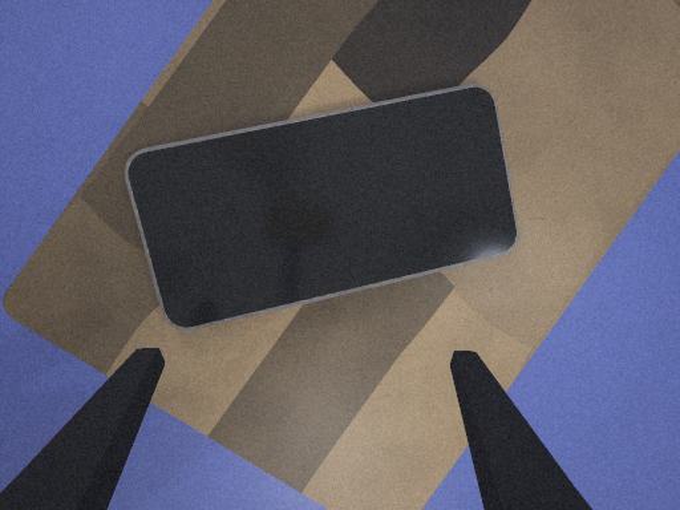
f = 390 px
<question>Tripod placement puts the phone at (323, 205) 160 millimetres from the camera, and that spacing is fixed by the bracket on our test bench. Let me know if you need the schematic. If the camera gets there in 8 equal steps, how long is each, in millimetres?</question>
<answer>20 millimetres</answer>
